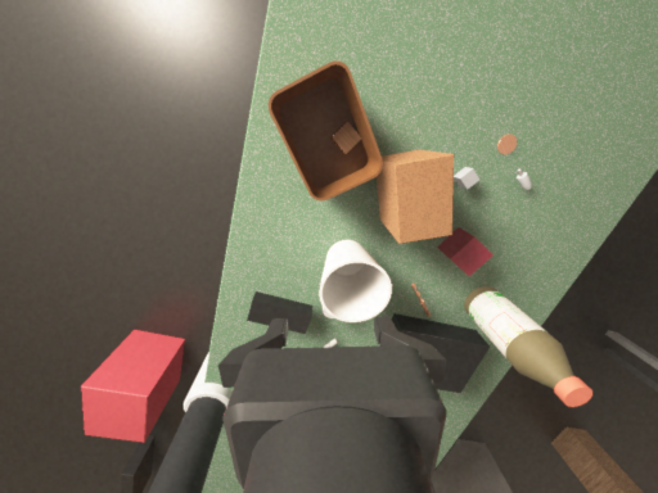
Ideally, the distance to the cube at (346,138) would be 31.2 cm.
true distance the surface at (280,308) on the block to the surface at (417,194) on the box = 25.9 cm
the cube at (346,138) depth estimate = 31 cm
